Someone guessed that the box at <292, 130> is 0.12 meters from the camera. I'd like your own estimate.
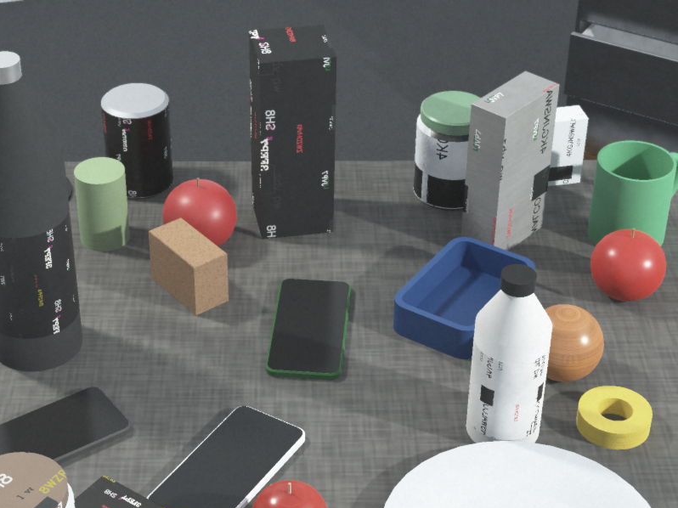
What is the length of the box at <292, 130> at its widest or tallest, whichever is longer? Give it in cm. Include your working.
Distance from the camera ≈ 160.1 cm
Opposite edges: (292, 27), (296, 235)
Size in pixels = √((296 − 292)² + (235 − 27)²) = 208 px
Focal length ≈ 1530 px
Physical size = distance from the camera × size in pixels ÷ focal length = 160.1 × 208 ÷ 1530 = 21.8 cm
